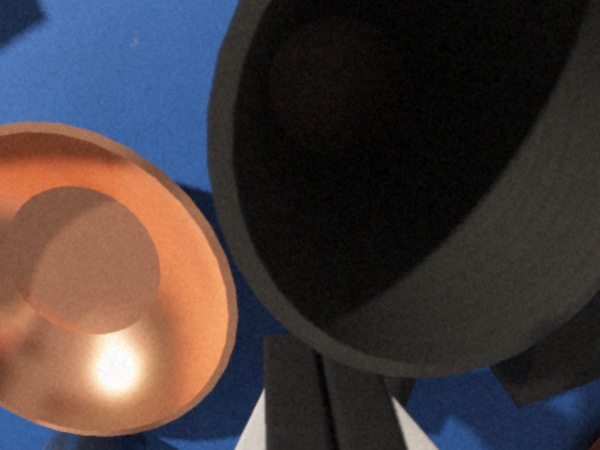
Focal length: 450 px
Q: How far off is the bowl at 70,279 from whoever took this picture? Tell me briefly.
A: About 0.155 m from the camera.
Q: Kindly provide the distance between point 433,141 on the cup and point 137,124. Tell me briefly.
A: About 0.096 m, straight-line.
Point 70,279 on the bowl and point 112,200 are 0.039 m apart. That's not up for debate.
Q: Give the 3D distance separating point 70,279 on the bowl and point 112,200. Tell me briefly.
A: 0.039 m
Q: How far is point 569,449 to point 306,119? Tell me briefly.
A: I get 0.311 m.
